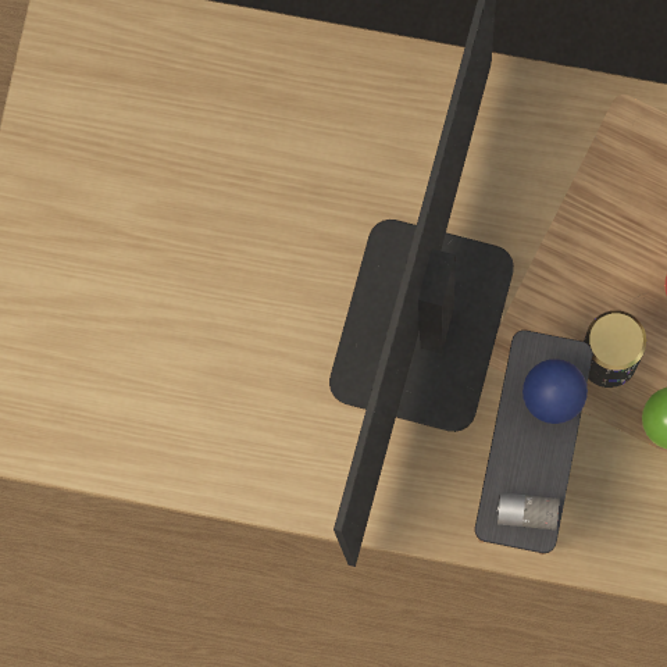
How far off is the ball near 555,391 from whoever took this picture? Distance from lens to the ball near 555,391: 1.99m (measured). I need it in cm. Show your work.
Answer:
Depth = 199.0 cm (as stated)
Answer: 199.0 cm
